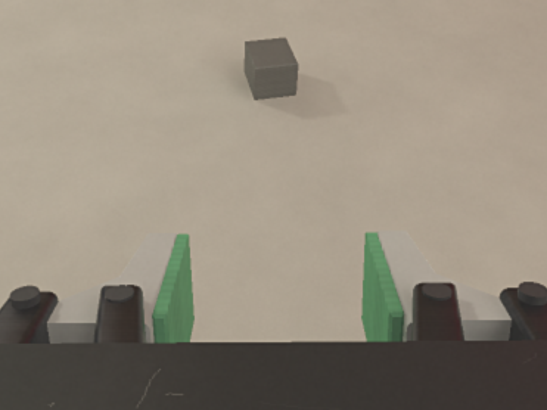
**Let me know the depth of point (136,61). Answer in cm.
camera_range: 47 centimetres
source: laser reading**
47 centimetres.

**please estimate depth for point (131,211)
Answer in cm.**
36.6 centimetres.

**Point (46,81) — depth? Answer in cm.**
44.8 centimetres.

